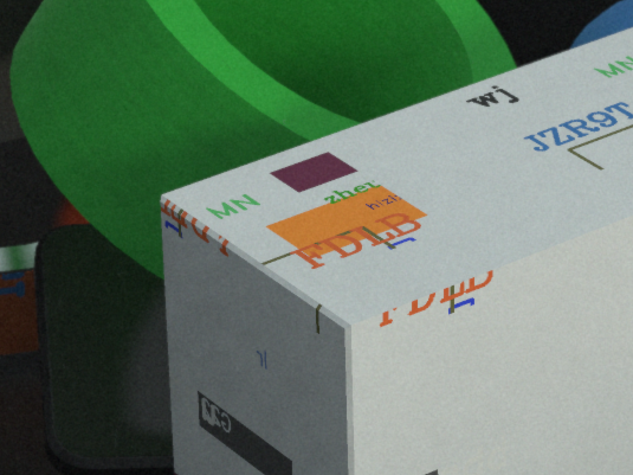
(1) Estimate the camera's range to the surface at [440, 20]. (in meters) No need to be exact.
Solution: The surface at [440, 20] has a depth from the camera of 0.82 m.
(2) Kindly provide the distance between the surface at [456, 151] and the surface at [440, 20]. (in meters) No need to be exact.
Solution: The surface at [456, 151] and the surface at [440, 20] are 0.14 m apart.
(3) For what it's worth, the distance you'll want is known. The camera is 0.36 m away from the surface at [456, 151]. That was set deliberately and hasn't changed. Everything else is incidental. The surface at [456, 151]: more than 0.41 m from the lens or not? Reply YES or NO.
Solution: NO
